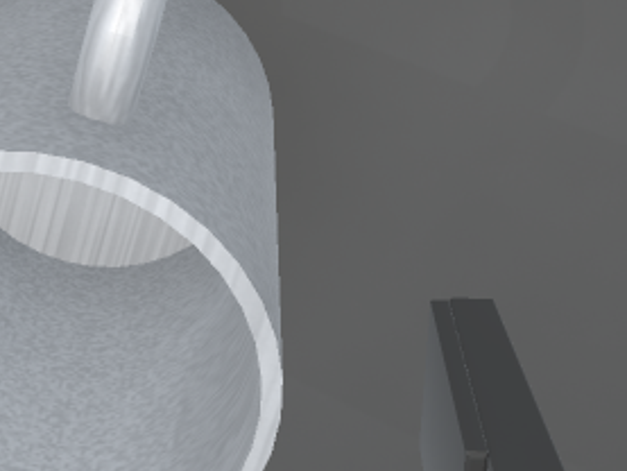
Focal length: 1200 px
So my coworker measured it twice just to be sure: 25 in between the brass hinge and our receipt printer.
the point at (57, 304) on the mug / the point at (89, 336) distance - 0.5 in
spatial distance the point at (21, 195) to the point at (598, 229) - 5.2 in
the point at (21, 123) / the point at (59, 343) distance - 3.6 in
